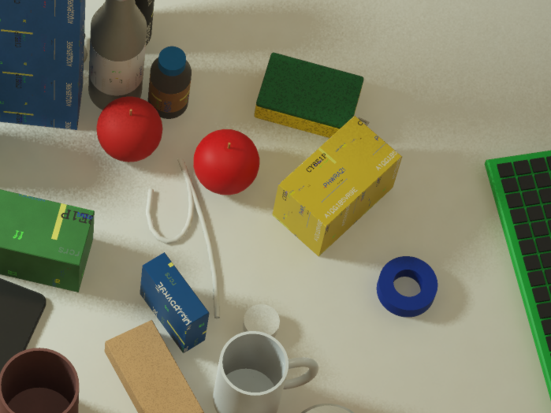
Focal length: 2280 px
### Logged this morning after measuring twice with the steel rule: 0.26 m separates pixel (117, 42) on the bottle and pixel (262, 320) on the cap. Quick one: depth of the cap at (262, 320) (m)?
1.89

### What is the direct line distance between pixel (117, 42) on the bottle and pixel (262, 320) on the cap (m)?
0.26

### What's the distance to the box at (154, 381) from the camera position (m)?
1.85

